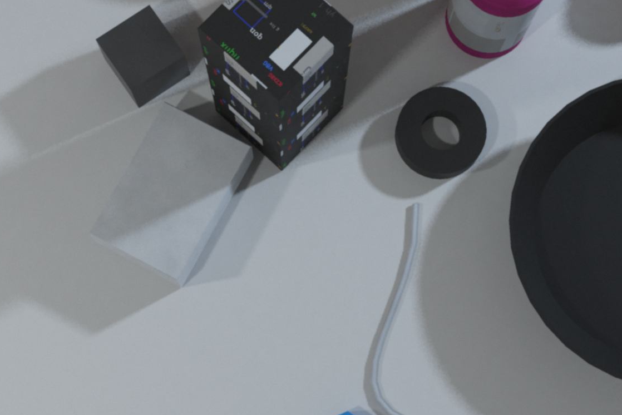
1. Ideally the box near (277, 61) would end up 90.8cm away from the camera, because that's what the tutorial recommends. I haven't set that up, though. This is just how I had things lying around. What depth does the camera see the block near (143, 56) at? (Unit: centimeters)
94.8
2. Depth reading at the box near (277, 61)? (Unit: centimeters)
79.6
